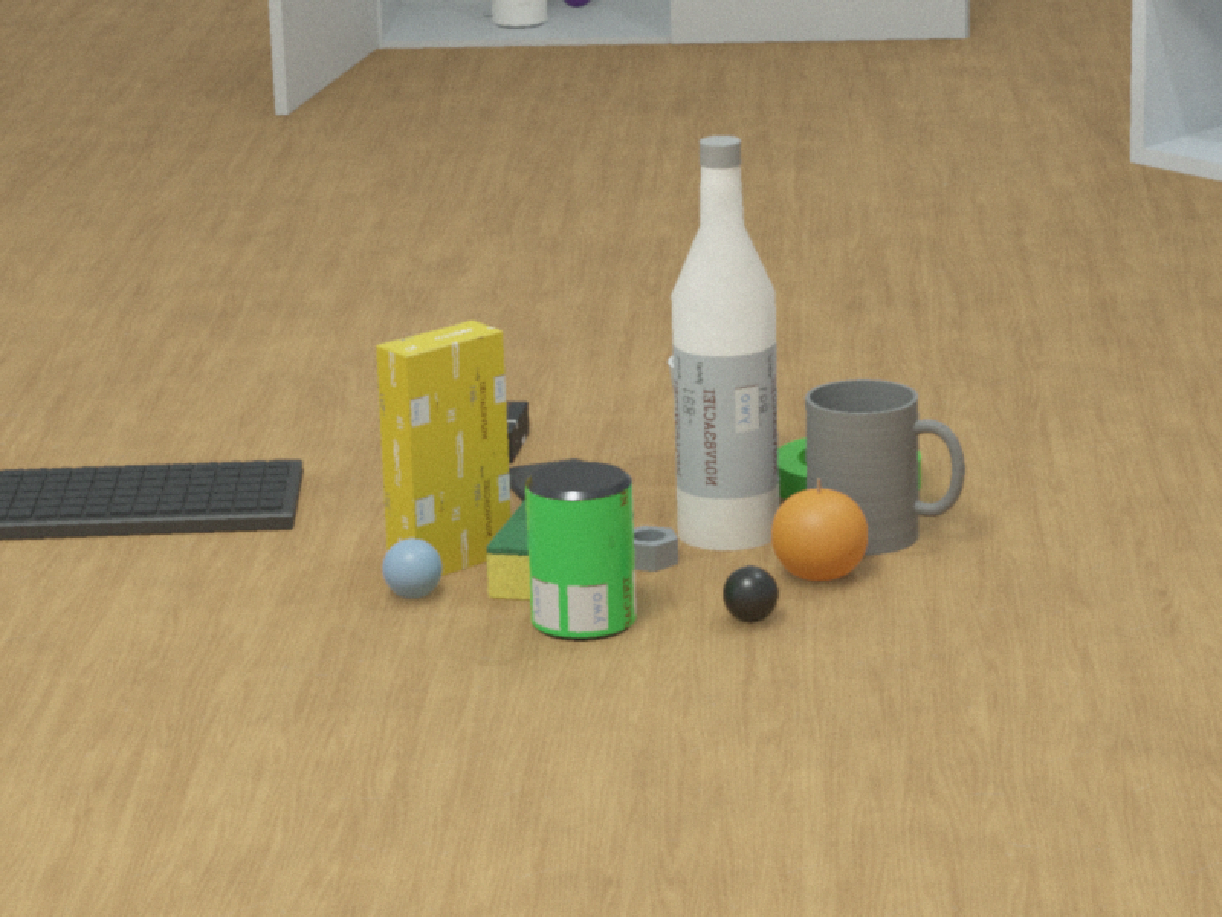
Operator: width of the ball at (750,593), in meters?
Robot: 0.04 meters
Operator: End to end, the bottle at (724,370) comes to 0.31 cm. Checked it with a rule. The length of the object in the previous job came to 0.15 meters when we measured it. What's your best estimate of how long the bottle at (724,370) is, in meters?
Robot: I think there's been a mix-up: it looks like 0.31 meters, not 0.31 cm.
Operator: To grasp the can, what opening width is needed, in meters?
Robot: 0.07 meters
